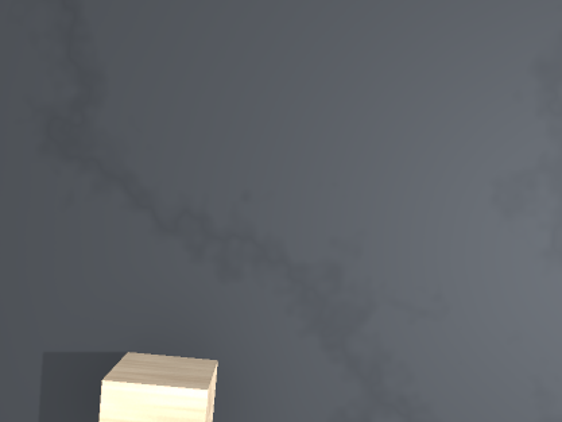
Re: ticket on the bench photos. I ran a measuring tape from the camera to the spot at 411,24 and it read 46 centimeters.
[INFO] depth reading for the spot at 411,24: 46 centimeters
